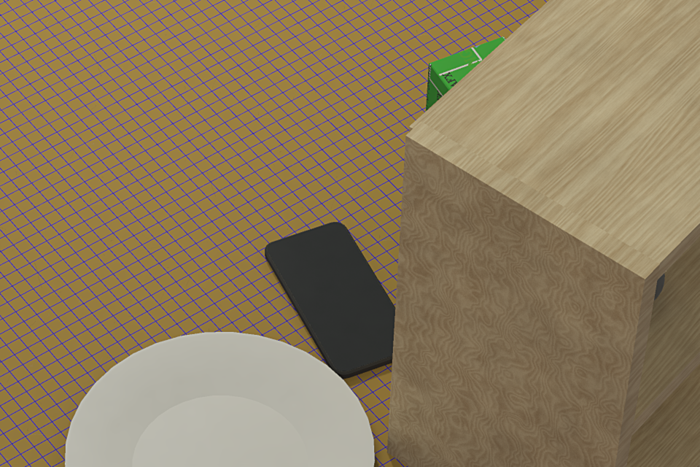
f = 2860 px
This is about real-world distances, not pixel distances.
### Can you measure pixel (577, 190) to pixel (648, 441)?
About 0.34 m

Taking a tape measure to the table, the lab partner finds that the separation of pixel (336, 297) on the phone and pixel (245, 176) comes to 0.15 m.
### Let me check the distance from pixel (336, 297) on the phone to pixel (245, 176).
0.15 m

